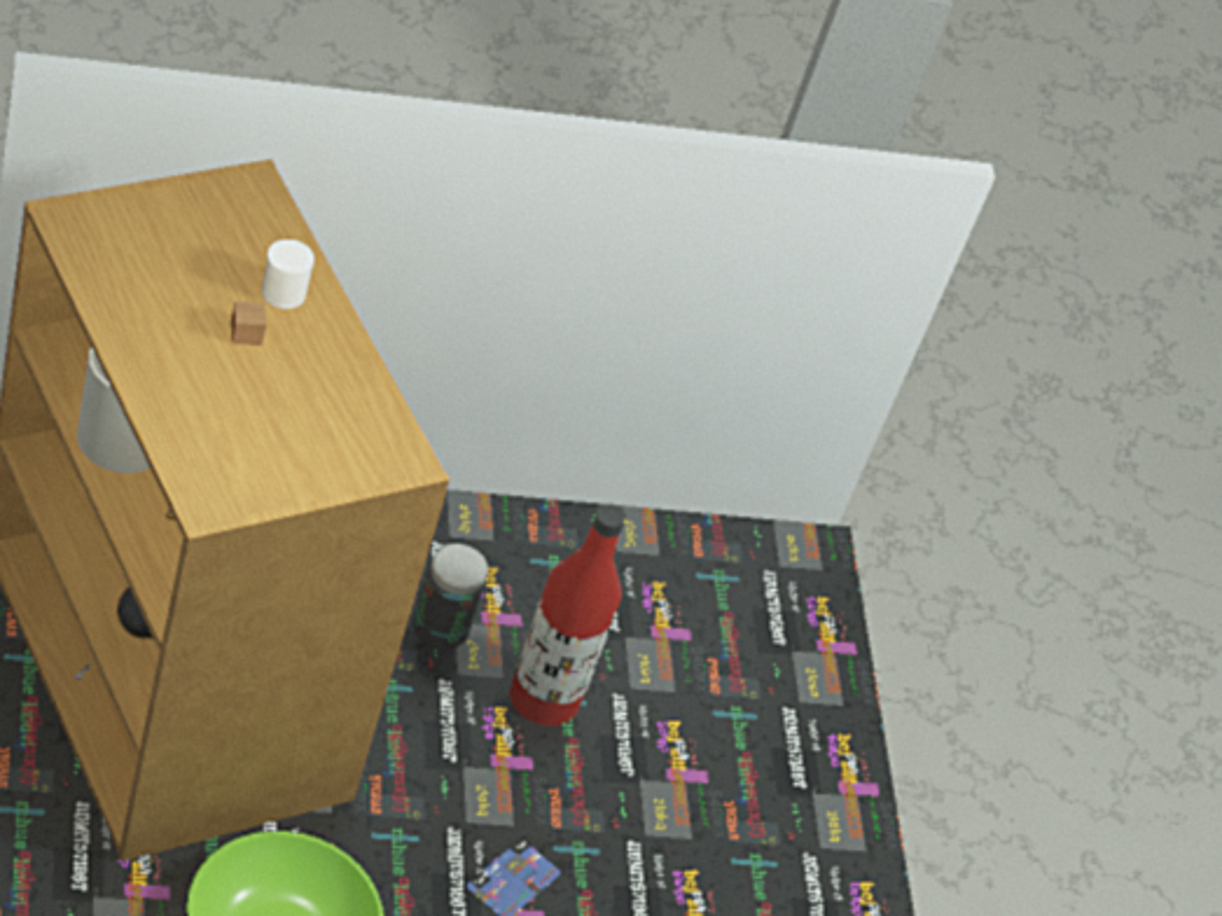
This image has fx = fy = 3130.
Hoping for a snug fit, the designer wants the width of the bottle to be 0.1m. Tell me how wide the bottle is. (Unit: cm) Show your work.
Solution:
Depth ≈ 314.1 cm
Opposite edges: (539, 600), (607, 626)
Apparent span = sqrt((607 - 539)^2 + (626 - 600)^2) = 73 px
True span = depth * apparent span / focal length = 314.1 * 73 / 3130 = 7.3 cm
